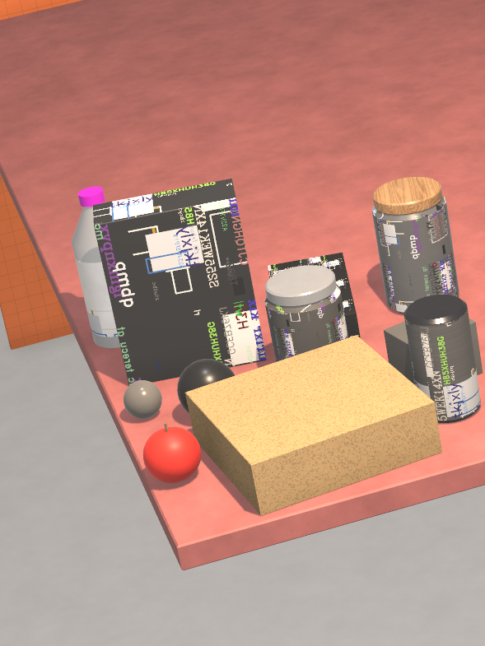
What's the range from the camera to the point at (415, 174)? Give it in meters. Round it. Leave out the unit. 2.9
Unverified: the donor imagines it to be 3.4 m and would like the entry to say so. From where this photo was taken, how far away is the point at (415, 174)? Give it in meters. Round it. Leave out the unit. 2.9
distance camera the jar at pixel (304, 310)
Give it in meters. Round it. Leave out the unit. 2.4
